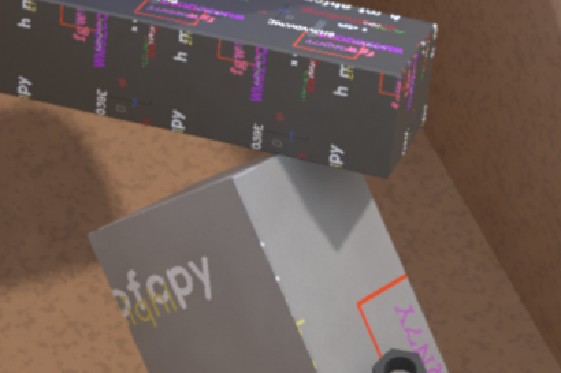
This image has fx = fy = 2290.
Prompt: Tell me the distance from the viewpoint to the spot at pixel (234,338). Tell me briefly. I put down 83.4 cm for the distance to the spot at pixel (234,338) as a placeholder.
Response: Depth: 75 cm.

